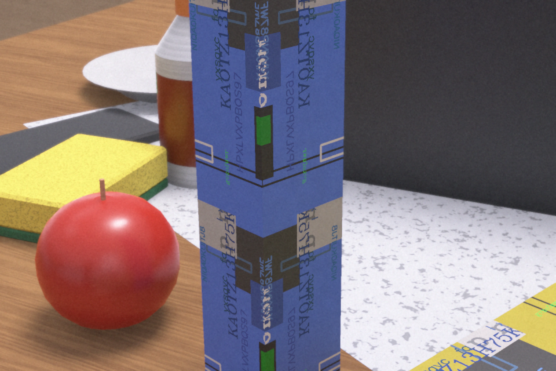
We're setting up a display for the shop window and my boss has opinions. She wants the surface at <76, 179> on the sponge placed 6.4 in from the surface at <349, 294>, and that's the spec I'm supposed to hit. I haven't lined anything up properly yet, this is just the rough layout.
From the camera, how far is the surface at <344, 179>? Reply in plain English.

The surface at <344, 179> sits about 25.8 in away.

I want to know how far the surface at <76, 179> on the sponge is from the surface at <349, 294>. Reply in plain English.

approx 7.2 in

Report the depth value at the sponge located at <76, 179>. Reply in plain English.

That's 23.1 in.

